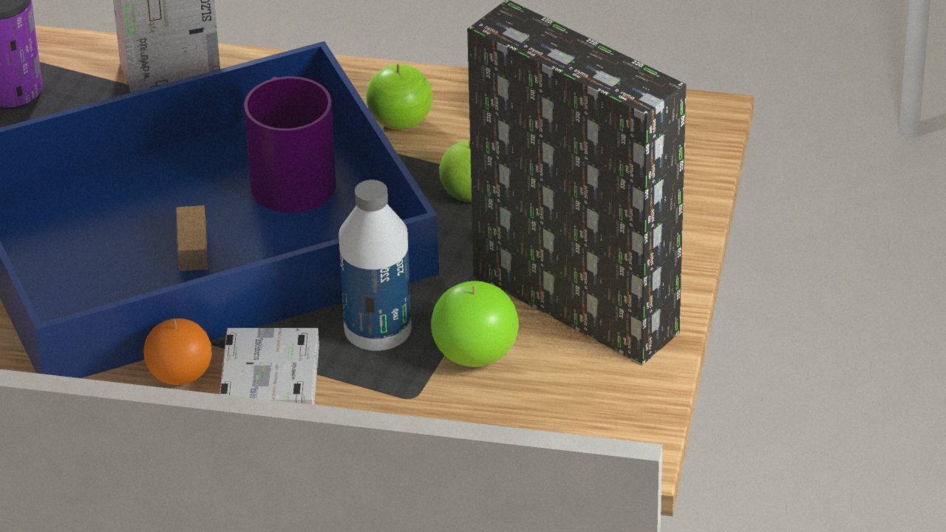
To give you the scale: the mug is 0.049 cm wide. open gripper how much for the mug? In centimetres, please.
It looks closer to 8 cm, so I'd double-check that 0.049 cm.
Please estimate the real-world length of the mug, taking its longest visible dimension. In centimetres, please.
13 cm.
